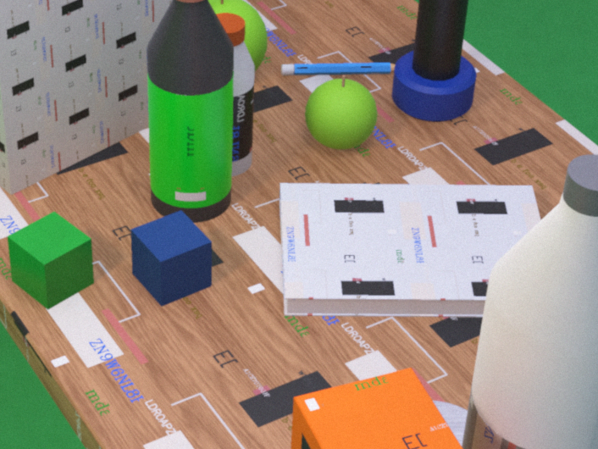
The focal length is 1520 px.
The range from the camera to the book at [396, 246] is 116 centimetres.
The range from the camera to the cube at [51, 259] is 109 centimetres.
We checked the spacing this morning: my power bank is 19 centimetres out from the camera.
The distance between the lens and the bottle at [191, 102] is 113 centimetres.
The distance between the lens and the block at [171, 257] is 110 centimetres.
